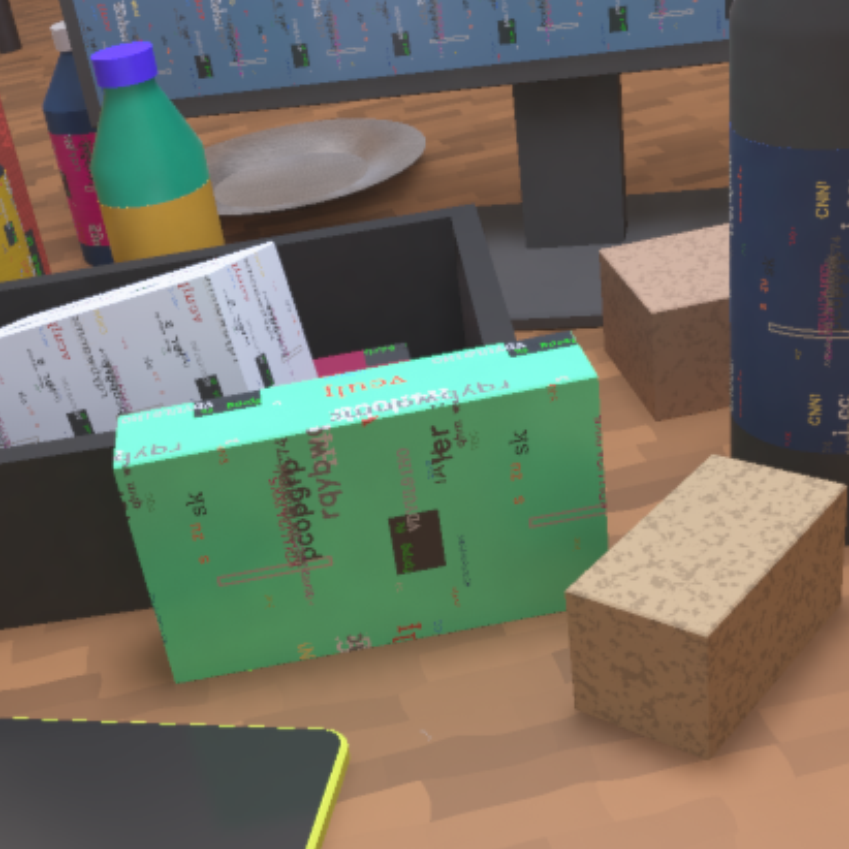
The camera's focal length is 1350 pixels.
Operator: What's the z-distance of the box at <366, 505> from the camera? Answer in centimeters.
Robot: 46.5 centimetres
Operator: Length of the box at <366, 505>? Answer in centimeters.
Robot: 16.3 centimetres
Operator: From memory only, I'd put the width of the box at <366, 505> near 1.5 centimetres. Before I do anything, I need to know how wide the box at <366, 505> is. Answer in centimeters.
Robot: 9.9 centimetres
